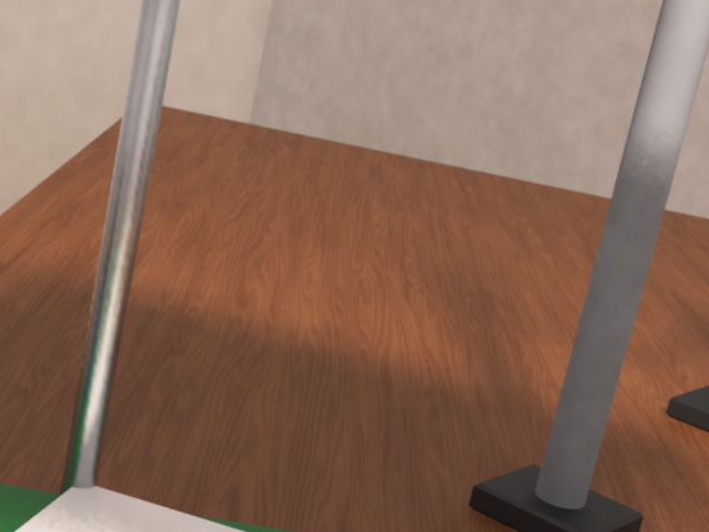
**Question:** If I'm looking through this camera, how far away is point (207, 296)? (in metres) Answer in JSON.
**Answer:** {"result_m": 1.01}

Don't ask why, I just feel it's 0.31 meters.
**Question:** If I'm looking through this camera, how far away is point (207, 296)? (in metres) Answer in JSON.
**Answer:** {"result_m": 1.01}

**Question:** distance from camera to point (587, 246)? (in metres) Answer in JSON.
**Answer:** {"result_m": 1.5}

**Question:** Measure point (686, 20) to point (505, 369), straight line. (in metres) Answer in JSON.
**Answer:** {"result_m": 0.39}

